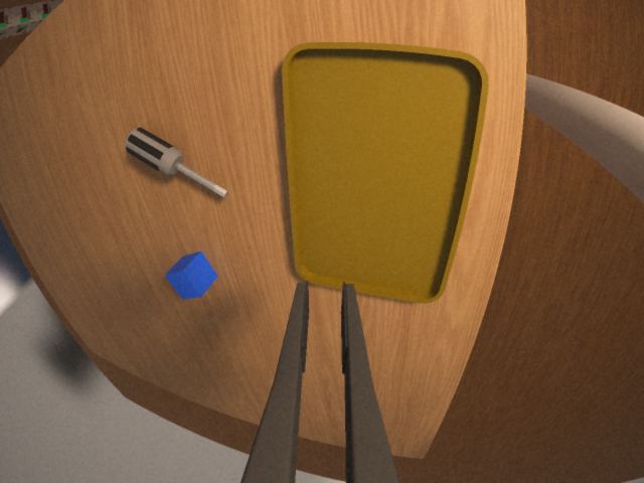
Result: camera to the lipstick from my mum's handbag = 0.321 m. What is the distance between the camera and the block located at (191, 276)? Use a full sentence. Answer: The scene depth at the block located at (191, 276) is 0.275 m.
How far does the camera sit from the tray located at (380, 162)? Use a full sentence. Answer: The tray located at (380, 162) sits 0.192 m from the camera.
